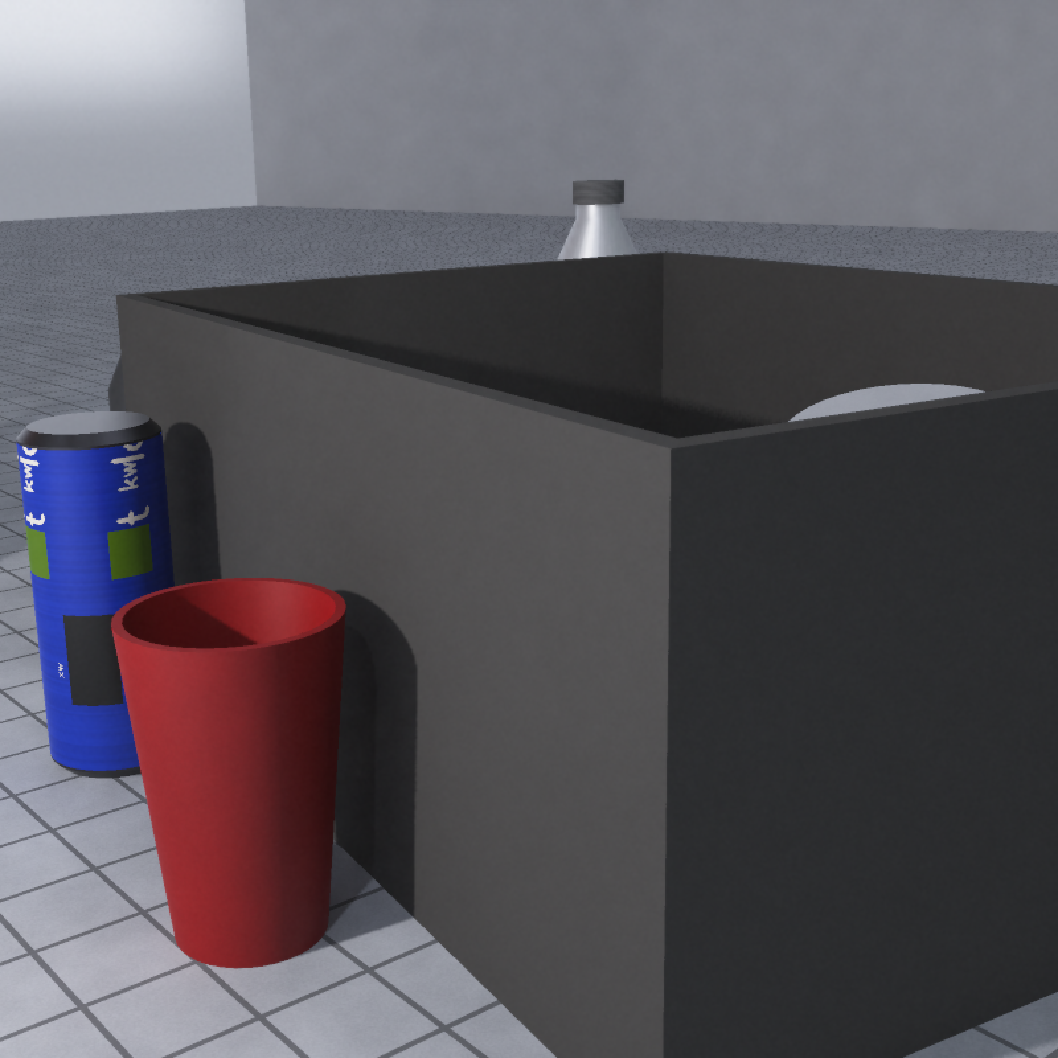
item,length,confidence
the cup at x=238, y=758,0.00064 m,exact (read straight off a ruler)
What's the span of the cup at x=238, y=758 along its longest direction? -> Roughly 0.115 m. The 0.00064 m figure must have the wrong number or unit.
